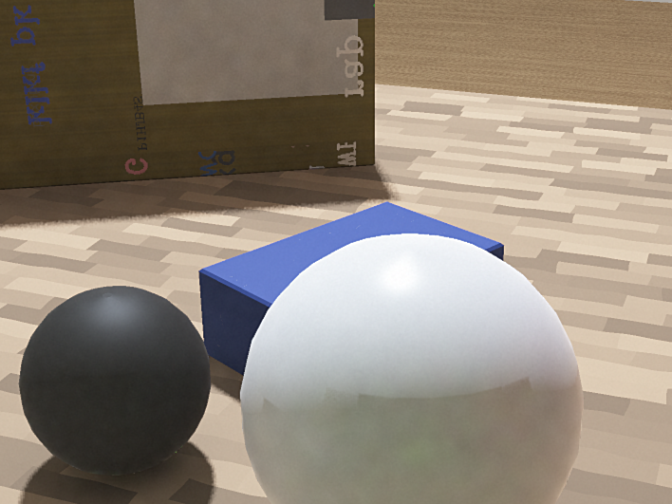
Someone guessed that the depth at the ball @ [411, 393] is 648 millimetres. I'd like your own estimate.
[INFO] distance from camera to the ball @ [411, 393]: 181 millimetres
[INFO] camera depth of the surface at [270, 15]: 411 millimetres
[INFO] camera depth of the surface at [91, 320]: 231 millimetres
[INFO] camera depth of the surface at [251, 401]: 200 millimetres
